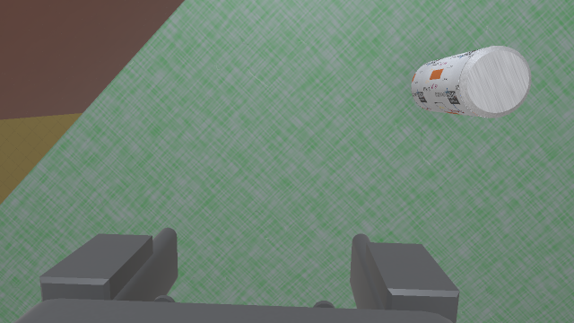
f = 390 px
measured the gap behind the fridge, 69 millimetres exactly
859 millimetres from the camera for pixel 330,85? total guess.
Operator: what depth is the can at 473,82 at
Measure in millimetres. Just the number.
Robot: 291
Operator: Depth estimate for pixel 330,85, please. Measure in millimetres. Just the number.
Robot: 425
